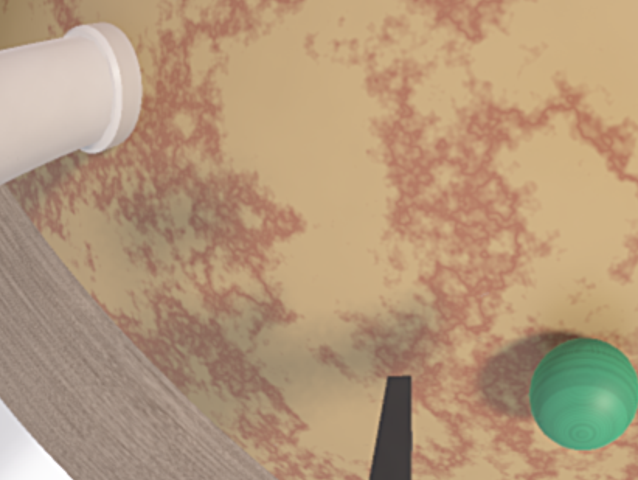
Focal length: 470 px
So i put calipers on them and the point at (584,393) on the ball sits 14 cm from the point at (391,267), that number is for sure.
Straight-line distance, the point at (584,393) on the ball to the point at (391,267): 14 cm.
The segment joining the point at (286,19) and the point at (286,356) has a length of 25.1 cm.
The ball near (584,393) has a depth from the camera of 20 cm.
